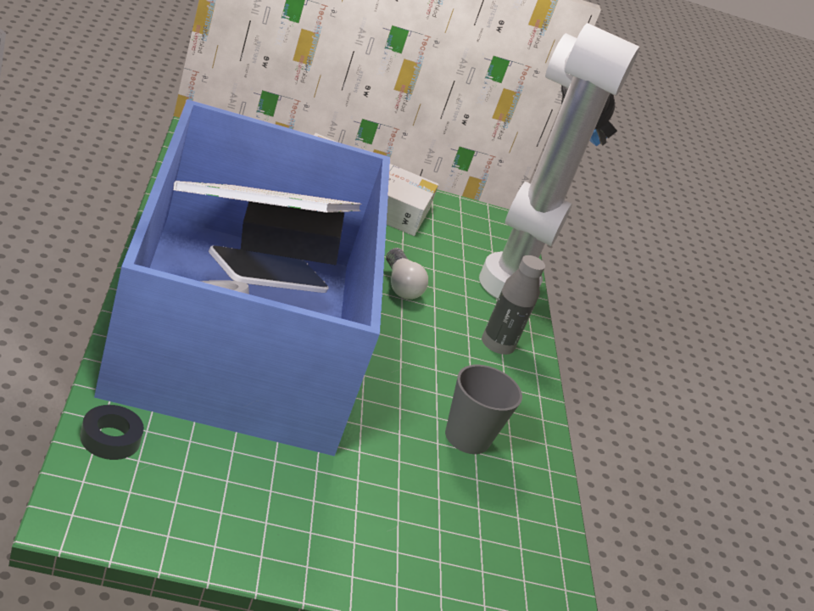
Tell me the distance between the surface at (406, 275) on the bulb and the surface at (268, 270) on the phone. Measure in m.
Approx. 0.23 m
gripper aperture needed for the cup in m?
Approx. 0.07 m
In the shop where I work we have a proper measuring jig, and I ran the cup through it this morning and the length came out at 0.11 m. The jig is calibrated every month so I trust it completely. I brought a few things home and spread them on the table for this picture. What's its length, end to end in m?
0.11 m
